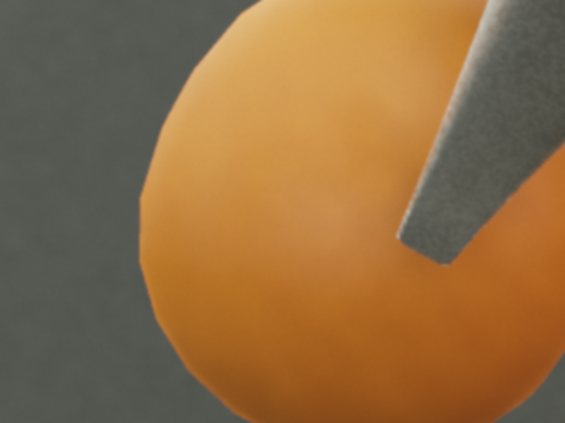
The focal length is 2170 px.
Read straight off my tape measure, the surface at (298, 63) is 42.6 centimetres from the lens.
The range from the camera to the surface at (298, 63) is 42.6 centimetres.
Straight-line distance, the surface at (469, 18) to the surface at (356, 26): 2.3 centimetres.
